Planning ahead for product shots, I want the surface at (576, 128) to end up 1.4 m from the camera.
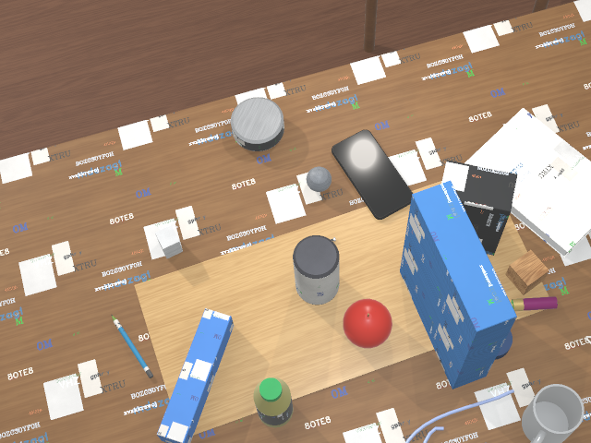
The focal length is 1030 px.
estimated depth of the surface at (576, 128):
1.65 m
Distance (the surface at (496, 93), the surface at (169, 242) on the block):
0.59 m
